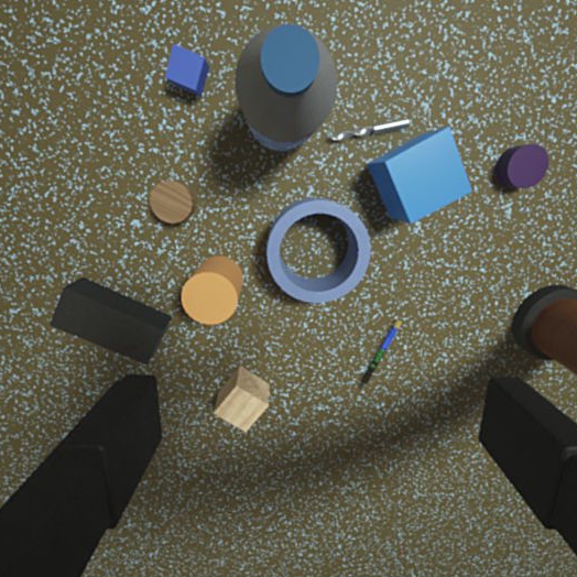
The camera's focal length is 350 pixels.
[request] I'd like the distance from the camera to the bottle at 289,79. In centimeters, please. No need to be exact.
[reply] It's roughly 18 centimeters from the lens.
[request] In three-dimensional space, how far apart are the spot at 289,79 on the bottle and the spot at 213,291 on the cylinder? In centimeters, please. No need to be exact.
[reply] I'd say 19 centimeters.
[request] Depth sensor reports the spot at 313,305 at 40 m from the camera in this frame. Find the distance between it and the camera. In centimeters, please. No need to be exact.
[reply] About 40 centimeters, going by the photo. Is 40 m a typo?
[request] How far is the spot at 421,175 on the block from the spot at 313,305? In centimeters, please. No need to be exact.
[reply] About 17 centimeters, straight-line.
